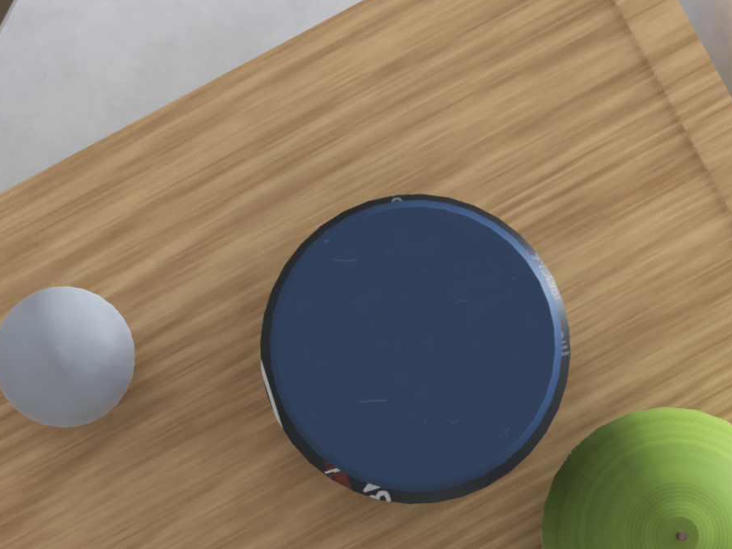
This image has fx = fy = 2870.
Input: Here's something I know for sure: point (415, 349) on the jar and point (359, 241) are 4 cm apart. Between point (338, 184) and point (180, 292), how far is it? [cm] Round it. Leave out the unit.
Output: 7
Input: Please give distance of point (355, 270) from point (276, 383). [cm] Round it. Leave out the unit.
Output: 5
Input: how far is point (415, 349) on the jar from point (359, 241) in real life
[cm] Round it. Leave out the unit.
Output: 4
